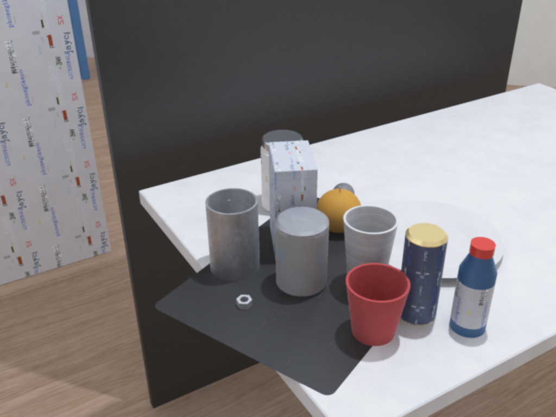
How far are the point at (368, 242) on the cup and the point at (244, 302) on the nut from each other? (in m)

0.189

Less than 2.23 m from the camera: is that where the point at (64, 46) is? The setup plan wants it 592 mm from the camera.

Yes.

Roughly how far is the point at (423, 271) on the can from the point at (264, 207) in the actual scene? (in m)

0.374

